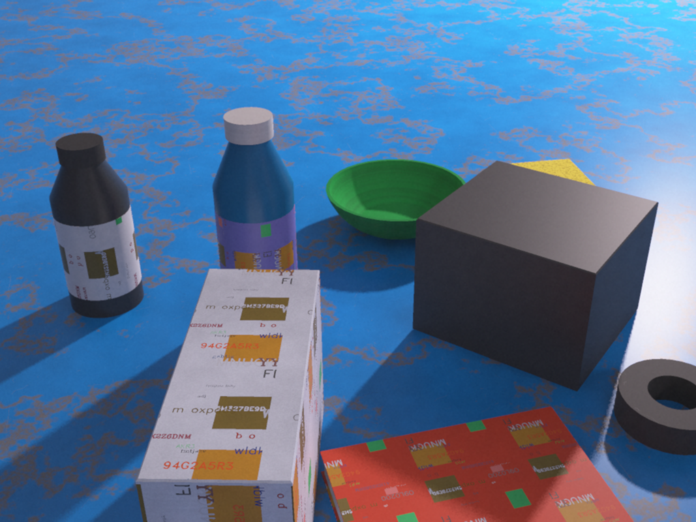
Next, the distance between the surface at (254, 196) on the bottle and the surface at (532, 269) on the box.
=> 175 mm.
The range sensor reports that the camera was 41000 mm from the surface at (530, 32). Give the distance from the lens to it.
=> About 1223 mm, going by the photo. Is 41000 mm a typo?
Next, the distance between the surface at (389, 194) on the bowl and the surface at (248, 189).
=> 247 mm.
